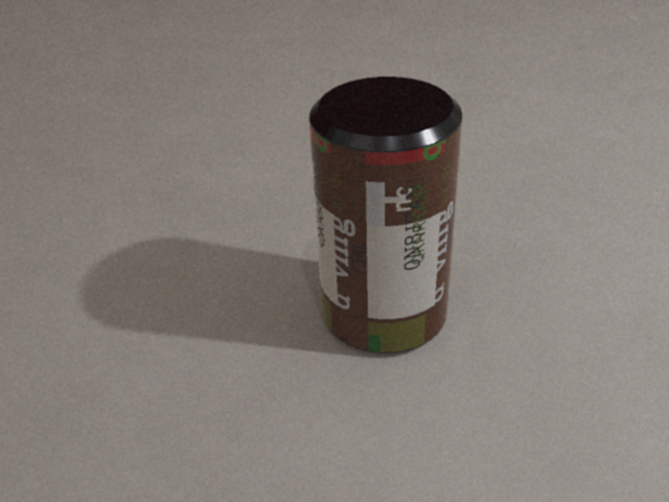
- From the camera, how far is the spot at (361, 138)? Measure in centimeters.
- 27.9 cm
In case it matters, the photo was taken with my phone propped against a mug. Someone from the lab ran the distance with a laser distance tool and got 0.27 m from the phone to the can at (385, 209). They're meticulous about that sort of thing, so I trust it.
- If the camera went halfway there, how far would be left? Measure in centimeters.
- 13.5 cm
